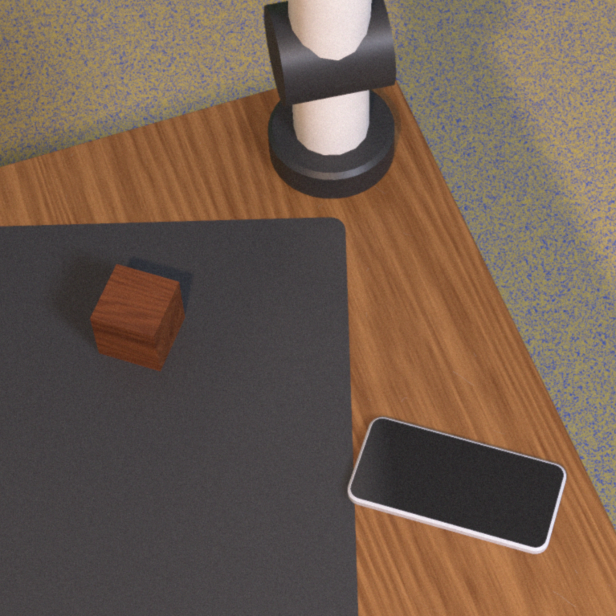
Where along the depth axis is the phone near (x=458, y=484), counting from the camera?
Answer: 129 cm
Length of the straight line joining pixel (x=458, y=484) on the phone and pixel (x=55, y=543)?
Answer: 30 cm
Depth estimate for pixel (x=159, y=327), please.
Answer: 132 cm
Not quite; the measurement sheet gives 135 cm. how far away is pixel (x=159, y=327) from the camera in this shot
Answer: 135 cm
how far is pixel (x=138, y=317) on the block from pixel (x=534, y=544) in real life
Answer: 35 cm
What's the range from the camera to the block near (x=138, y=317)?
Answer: 135 cm
